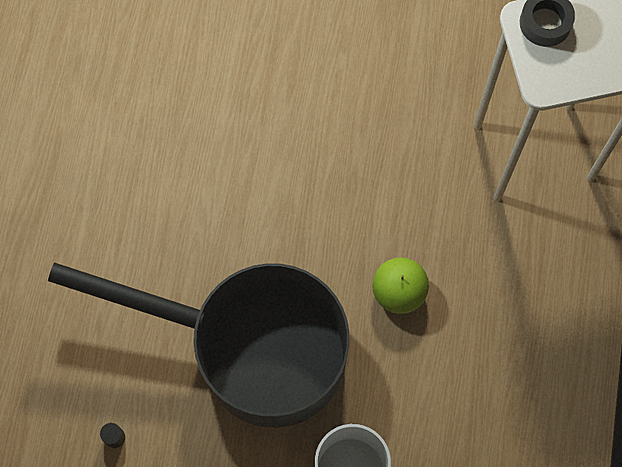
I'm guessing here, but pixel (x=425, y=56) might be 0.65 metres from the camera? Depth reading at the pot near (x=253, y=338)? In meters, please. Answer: Approximately 1.47 metres
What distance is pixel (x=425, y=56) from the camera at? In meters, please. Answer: Approximately 1.58 metres
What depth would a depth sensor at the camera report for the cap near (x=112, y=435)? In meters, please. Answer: Approximately 1.41 metres
